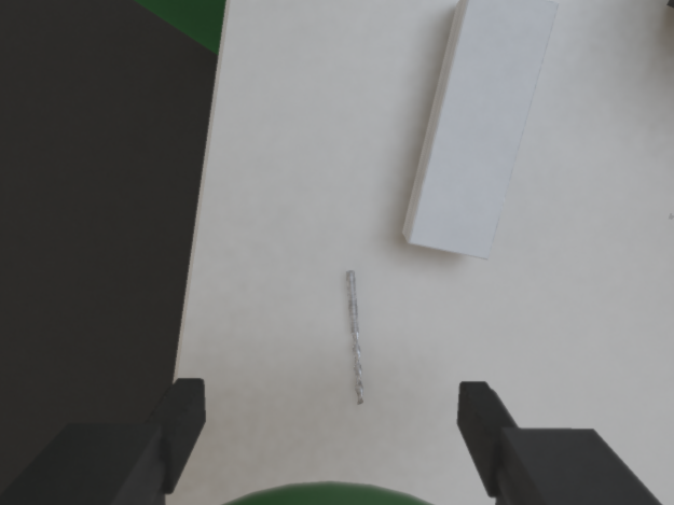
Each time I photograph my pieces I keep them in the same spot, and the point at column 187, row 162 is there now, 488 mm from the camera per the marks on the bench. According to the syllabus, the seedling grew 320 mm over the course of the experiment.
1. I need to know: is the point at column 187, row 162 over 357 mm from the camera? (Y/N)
Y
